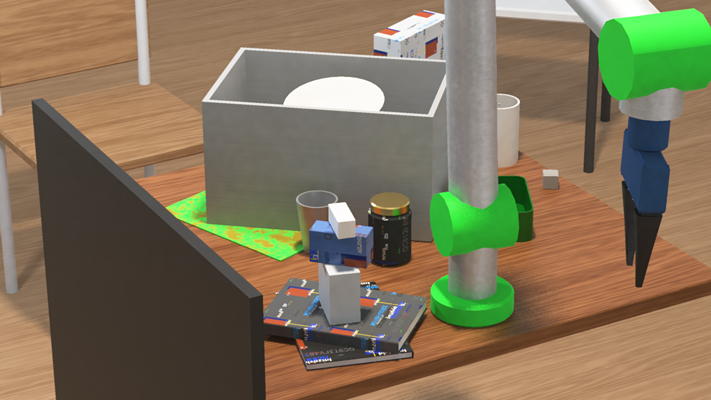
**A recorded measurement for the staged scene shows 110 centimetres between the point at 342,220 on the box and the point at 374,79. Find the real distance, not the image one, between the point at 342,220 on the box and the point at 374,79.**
Straight line: 110 centimetres.

